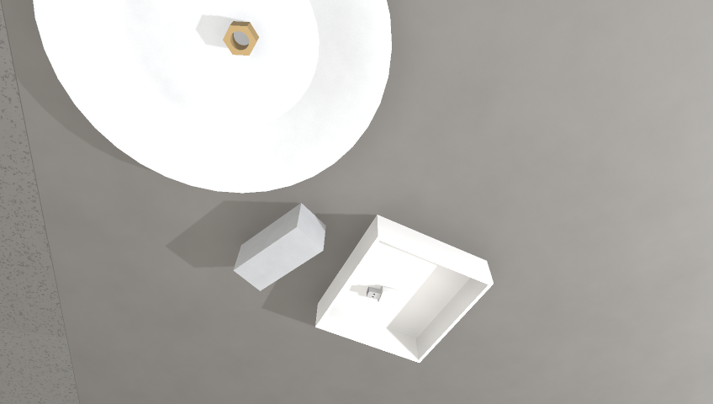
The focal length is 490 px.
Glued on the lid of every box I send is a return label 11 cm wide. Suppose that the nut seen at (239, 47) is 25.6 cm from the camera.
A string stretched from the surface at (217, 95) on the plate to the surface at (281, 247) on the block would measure 10 cm.
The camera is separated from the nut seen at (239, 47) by 25.6 cm.
